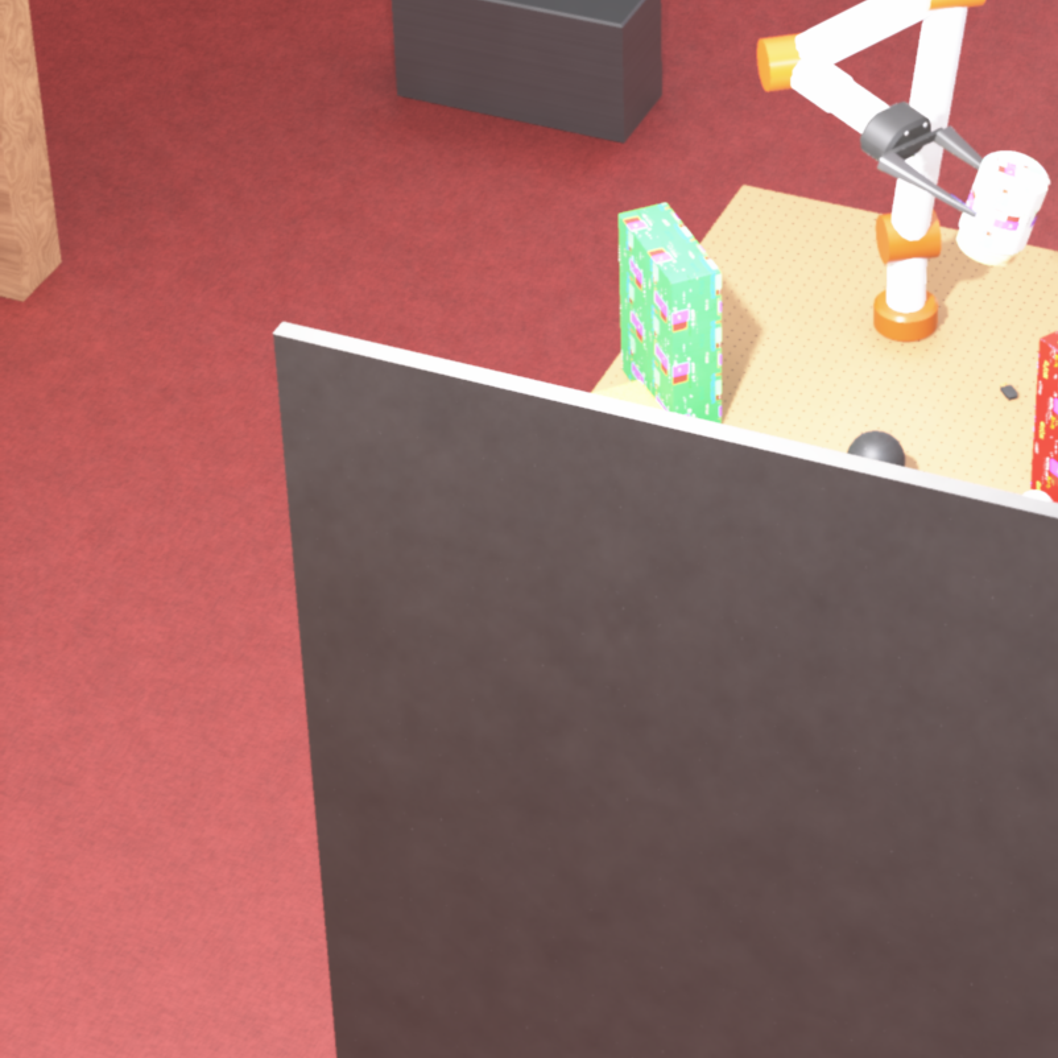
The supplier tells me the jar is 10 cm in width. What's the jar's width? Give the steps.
Physical size: about 10.0 cm (from the question)
So the width is 10.0 cm.
